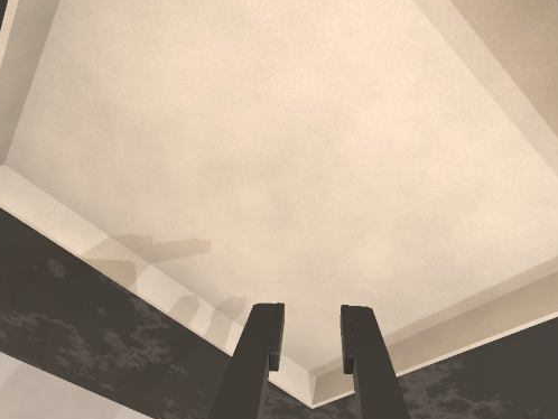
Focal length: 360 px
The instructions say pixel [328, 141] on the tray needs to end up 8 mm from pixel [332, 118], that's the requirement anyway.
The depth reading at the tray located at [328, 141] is 132 mm.
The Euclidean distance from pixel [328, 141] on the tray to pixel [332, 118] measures 9 mm.
